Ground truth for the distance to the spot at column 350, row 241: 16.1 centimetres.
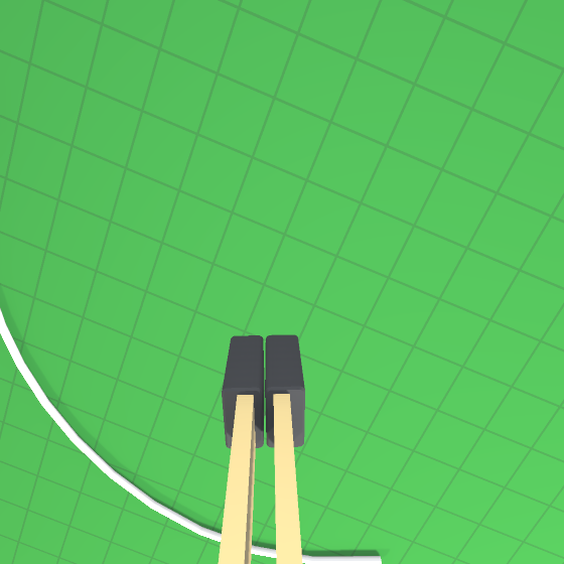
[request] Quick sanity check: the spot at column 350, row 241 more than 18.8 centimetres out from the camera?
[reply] No.
